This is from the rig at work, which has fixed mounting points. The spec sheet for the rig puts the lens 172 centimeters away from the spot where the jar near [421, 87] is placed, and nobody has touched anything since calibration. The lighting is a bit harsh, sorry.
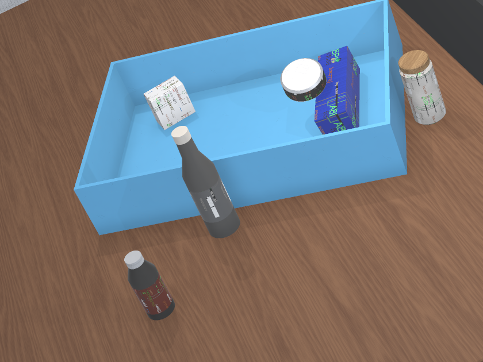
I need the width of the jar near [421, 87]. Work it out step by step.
Distance from the camera = 172.0 cm (as stated)
Endpoints: (406, 92), (437, 82)
Size in pixels = sqrt((437 - 406)^2 + (92 - 82)^2) = 33 px
Focal length: about 1180 px
Actual size = distance from the camera * size in pixels / focal length = 172.0 * 33 / 1180 = 4.8 cm
